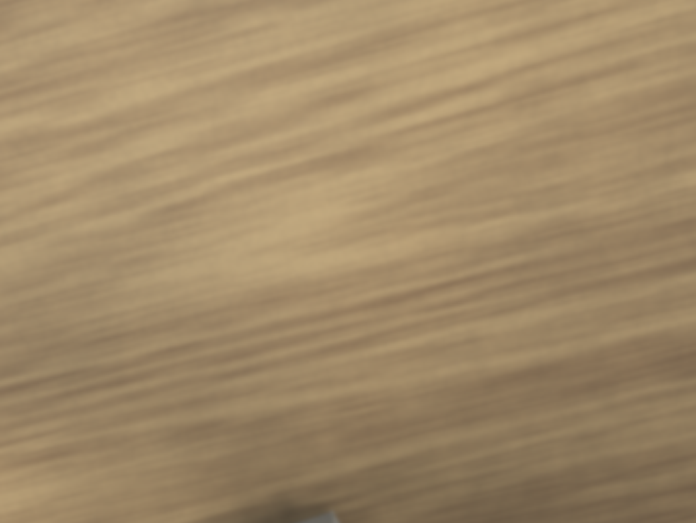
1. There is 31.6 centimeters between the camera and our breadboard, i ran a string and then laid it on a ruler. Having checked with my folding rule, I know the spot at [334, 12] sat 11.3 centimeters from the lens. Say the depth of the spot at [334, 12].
11.3 centimeters
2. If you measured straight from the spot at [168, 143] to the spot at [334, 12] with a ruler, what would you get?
About 2.3 centimeters
